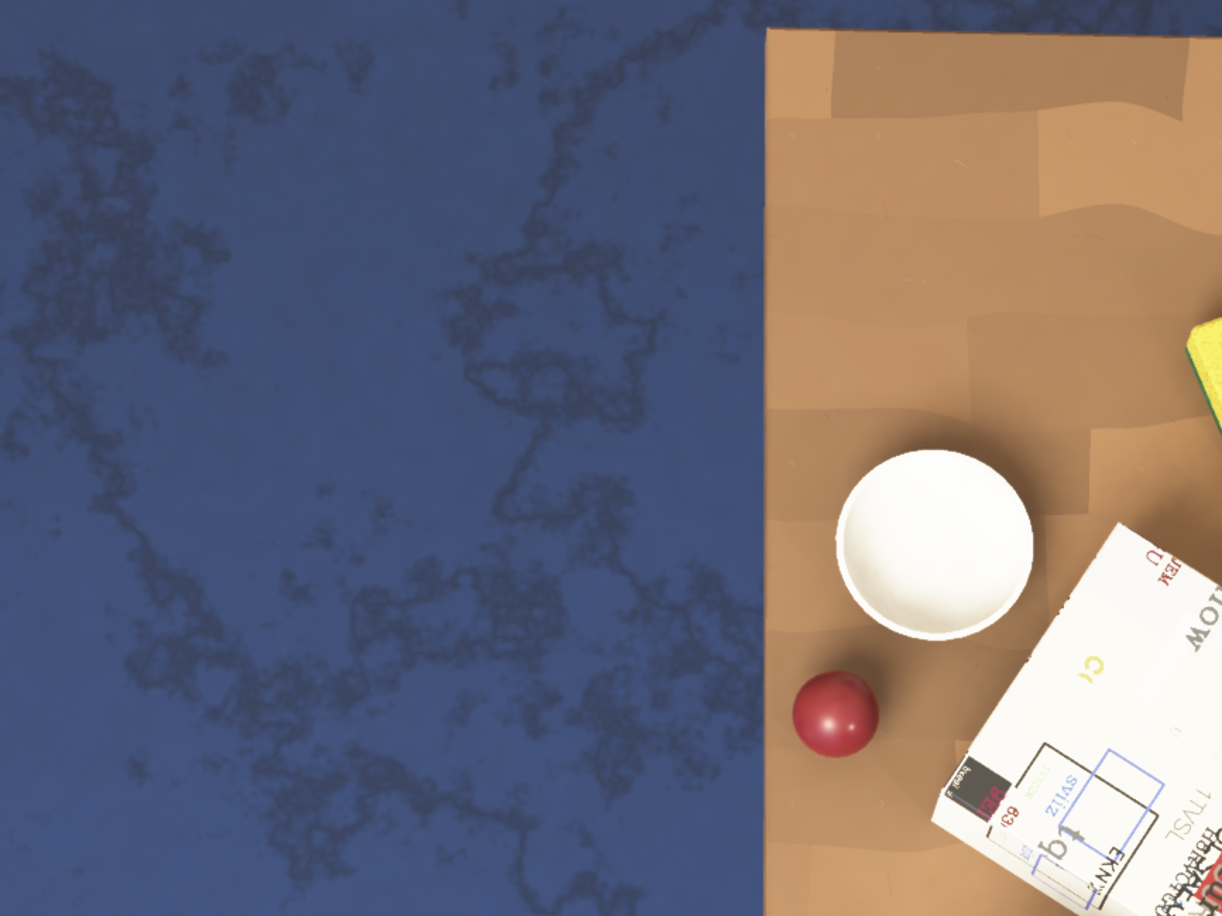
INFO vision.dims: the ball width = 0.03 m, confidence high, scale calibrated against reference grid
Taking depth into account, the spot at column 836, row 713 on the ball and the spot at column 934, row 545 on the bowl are 0.08 m apart.
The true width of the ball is 0.03 m.
